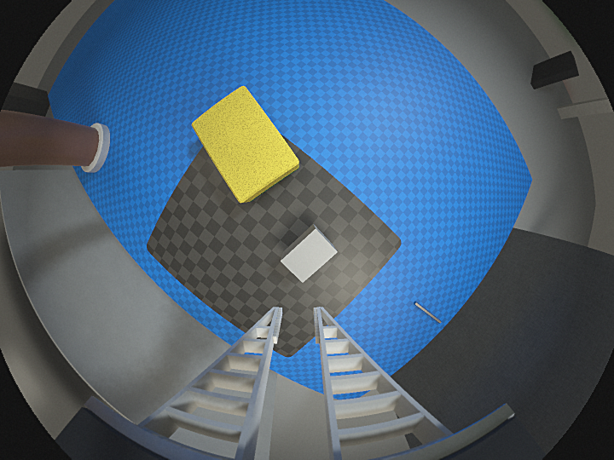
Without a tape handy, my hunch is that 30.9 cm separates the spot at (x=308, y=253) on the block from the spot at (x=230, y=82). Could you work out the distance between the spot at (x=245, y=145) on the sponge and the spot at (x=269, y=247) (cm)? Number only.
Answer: 12.4
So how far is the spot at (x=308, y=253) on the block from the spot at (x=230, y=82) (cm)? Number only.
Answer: 24.5
